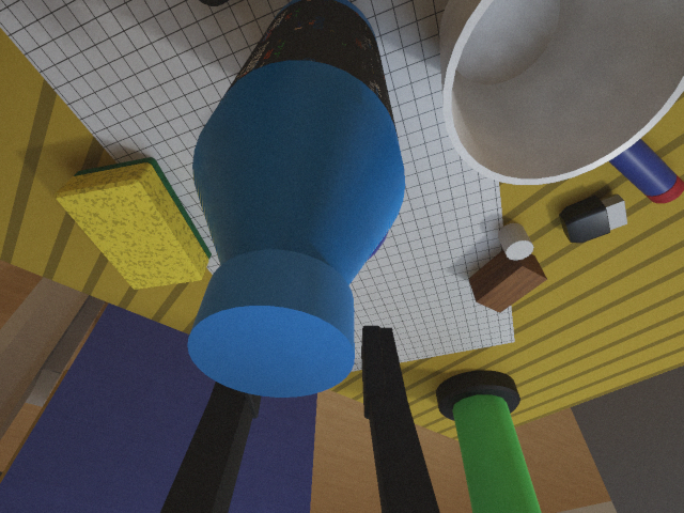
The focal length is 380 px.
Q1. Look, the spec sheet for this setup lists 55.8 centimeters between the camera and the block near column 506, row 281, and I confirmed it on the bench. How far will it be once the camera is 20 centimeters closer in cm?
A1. 35.8 centimeters.

